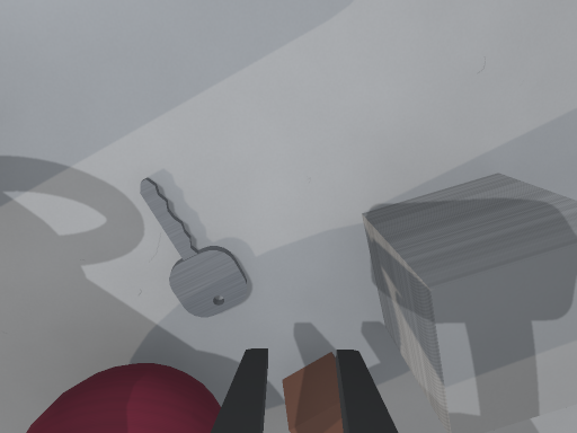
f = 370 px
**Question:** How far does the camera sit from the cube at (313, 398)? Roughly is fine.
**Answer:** In camera coordinates, the cube at (313, 398) has a depth of 13 cm.

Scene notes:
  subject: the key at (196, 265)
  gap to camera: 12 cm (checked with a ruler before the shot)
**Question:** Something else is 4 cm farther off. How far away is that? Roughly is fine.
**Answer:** It works out to 16 cm.

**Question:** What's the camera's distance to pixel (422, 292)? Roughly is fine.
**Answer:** Relative to the camera, pixel (422, 292) sits at a depth of 9 cm.

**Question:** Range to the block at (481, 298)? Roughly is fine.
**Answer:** The depth of the block at (481, 298) is 8 cm.

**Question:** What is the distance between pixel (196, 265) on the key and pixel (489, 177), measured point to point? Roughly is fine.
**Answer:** The straight-line distance between pixel (196, 265) on the key and pixel (489, 177) is 10 cm.

